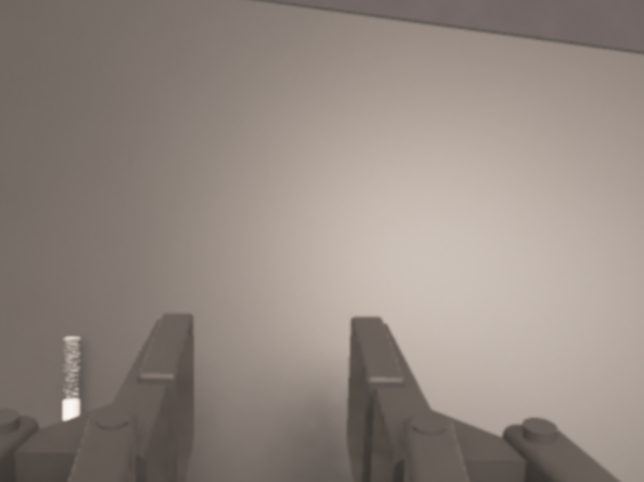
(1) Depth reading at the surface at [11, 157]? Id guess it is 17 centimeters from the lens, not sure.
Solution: 20.9 centimeters
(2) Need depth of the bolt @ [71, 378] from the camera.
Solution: 19.2 centimeters
